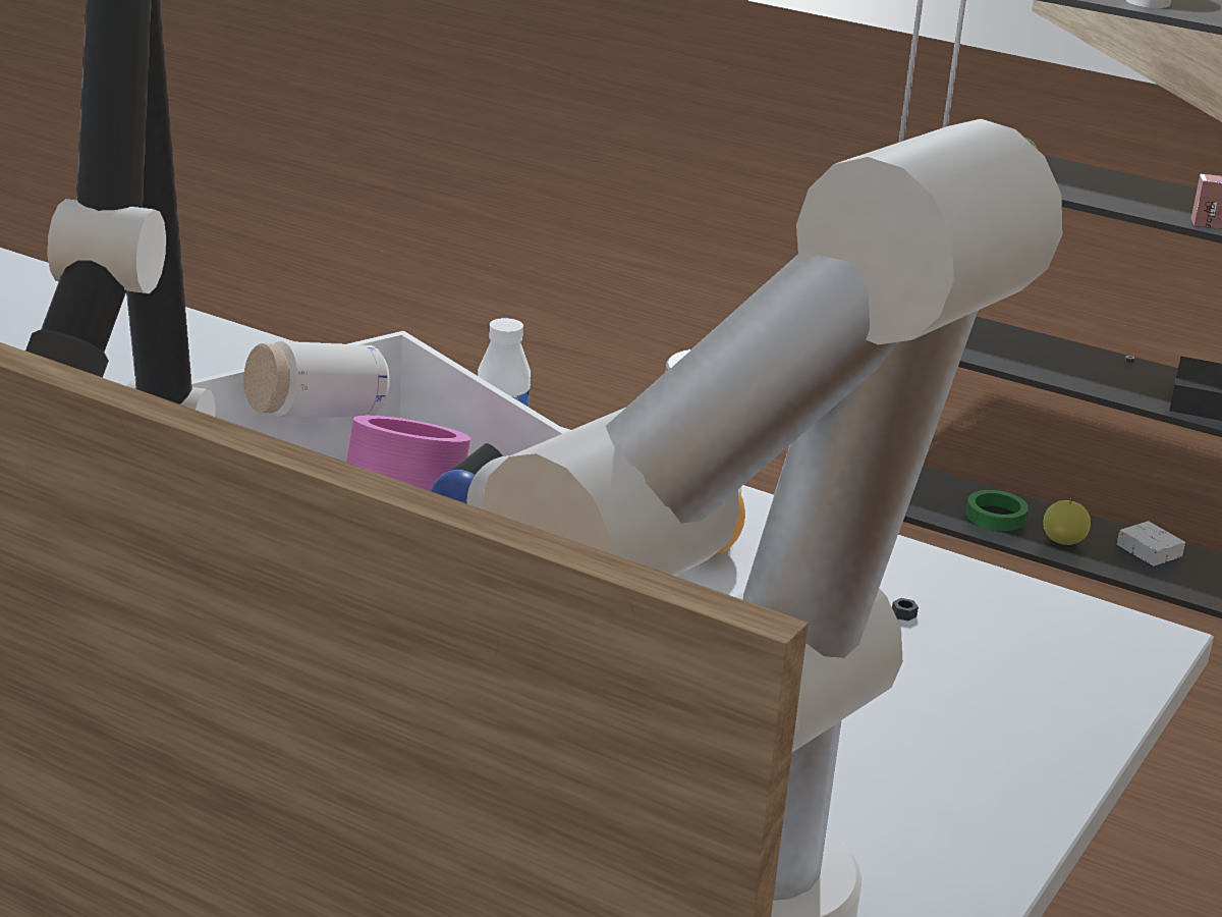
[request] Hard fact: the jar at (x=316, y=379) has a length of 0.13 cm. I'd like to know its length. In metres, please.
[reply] It looks closer to 0.13 m, so I'd double-check that 0.13 cm.
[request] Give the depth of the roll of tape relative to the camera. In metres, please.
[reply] 1.7 m.
